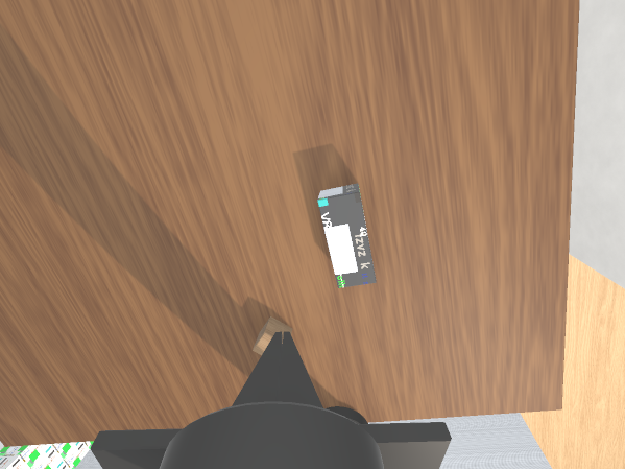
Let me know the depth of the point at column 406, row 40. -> 29.1 cm
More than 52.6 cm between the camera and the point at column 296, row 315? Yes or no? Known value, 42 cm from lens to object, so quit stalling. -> no
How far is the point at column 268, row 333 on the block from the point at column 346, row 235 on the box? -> 17.3 cm
